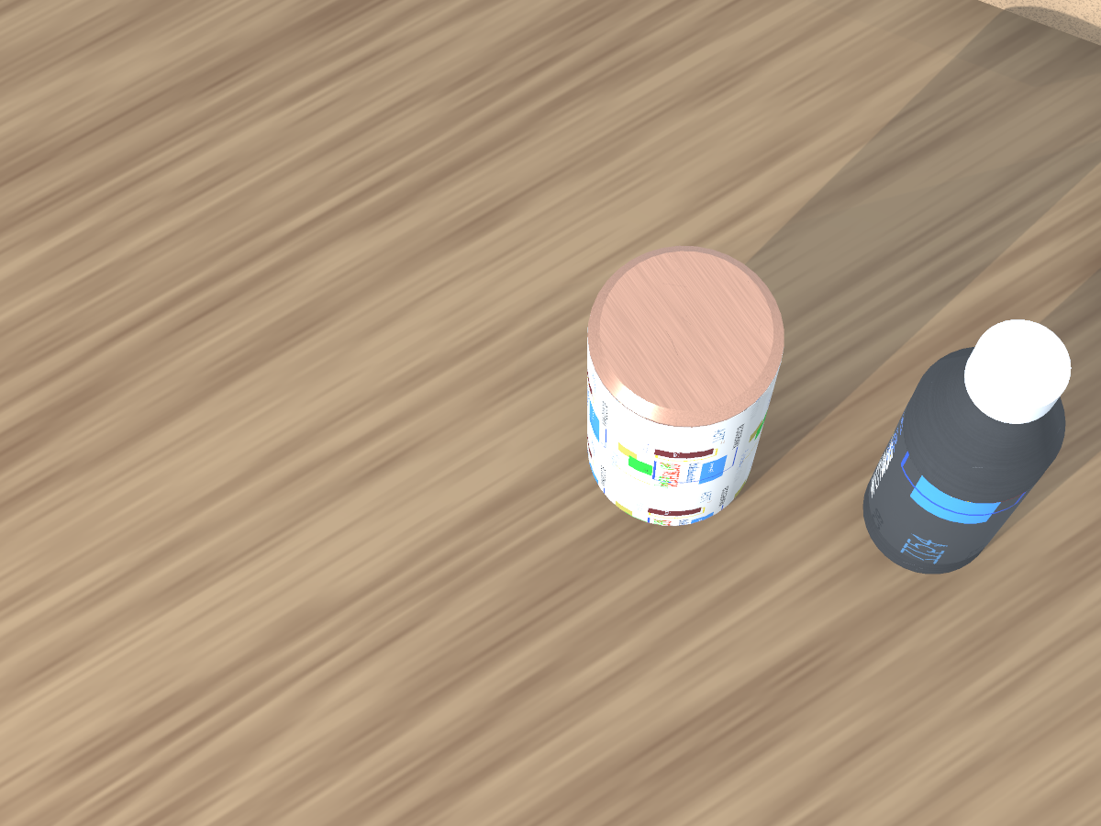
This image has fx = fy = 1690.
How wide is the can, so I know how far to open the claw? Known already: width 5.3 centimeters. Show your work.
Physical size ≈ 5.3 cm (your figure)
There's nothing to calculate: the width is 5.3 cm.
